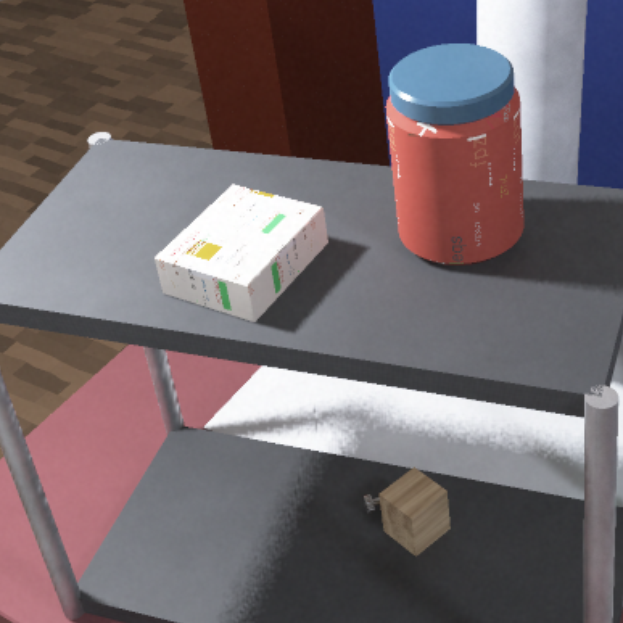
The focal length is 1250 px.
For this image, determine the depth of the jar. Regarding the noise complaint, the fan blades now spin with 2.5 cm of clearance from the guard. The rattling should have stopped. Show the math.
True size: about 12.8 cm
Opposite edges: (451, 44), (458, 264)
Size in pixels = sqrt((458 - 451)^2 + (264 - 44)^2) = 220 px
Distance from the camera = focal length * true size / size in pixels = 1250 * 12.8 / 220 = 72.7 cm
